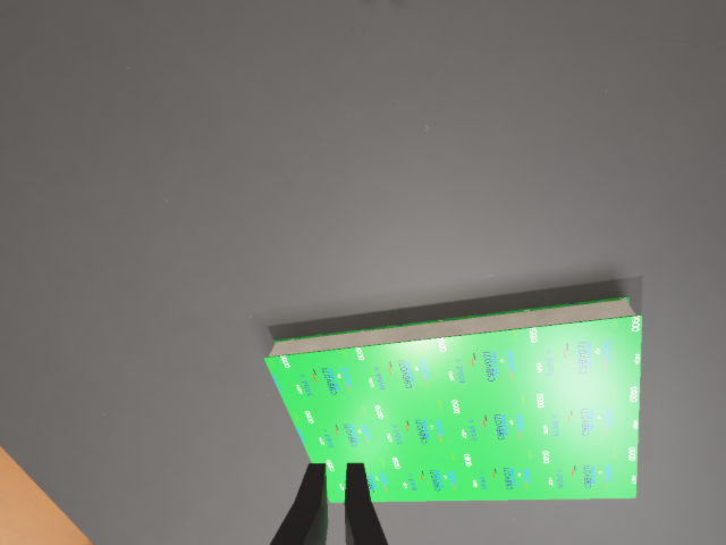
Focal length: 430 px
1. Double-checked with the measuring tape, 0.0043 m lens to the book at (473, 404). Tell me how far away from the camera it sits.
That 0.0043 m doesn't fit this picture. I'd estimate 0.303 m.
